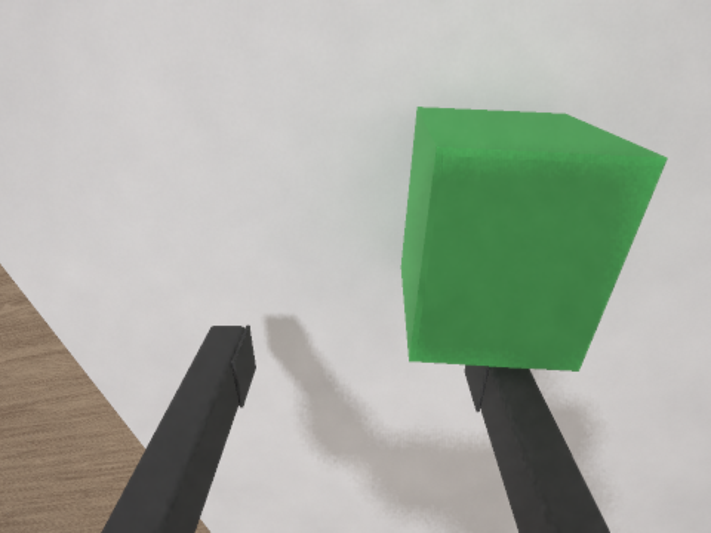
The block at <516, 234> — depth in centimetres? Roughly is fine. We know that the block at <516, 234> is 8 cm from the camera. 8 cm
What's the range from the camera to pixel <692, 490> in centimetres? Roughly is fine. 19 cm
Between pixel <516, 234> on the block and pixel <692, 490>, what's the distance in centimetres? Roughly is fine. 21 cm
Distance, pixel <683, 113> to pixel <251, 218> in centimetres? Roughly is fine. 13 cm
